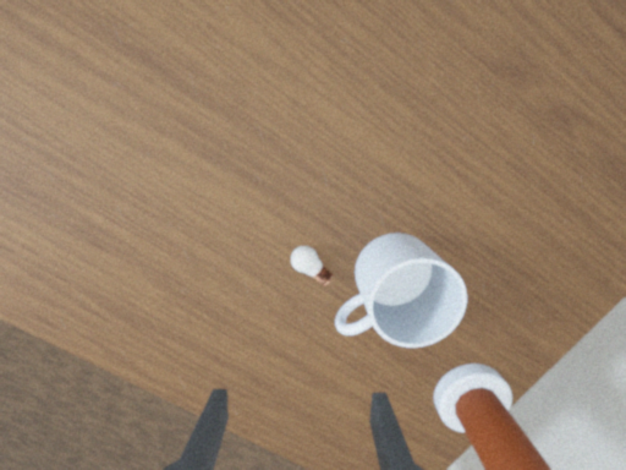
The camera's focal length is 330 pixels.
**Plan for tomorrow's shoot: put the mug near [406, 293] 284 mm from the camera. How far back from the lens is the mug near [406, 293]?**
374 mm

